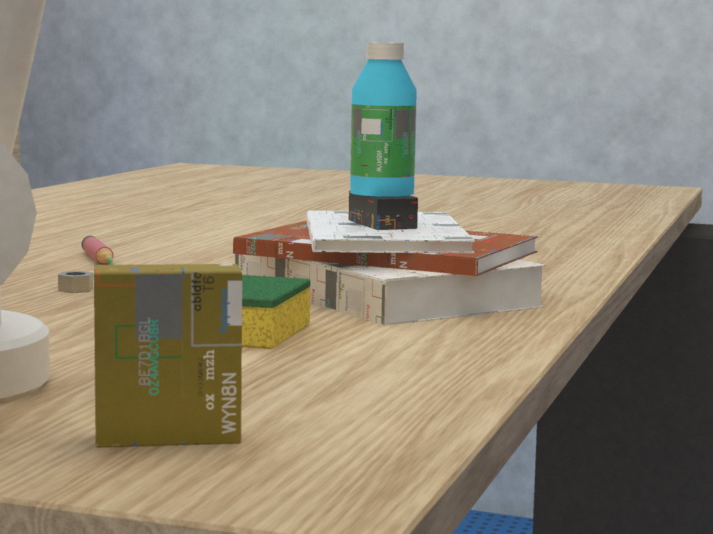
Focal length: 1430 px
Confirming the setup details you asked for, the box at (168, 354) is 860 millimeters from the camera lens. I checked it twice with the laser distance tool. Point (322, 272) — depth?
about 1322 millimeters
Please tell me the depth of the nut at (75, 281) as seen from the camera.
about 1374 millimeters
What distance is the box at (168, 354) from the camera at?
860 millimeters
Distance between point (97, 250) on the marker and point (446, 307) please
about 444 millimeters
